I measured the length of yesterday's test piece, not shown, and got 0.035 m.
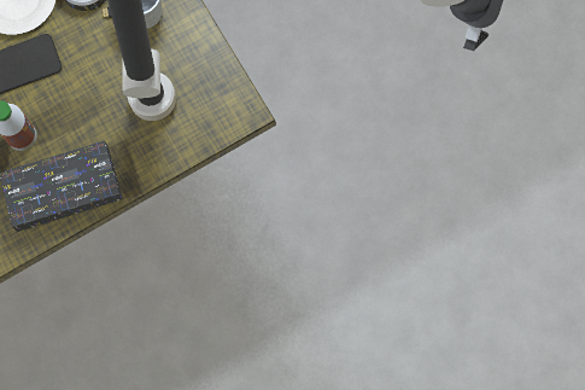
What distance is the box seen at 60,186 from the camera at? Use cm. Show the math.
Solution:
Real span ~ 17.7 cm
Opposite edges: (6, 202), (113, 169)
Span in pixels = sqrt((113 - 6)**2 + (202 - 169)**2) = 112 px
Focal length ~ 1440 px
Depth = focal length * real span / span in pixels = 1440 * 17.7 / 112 = 227.6 cm
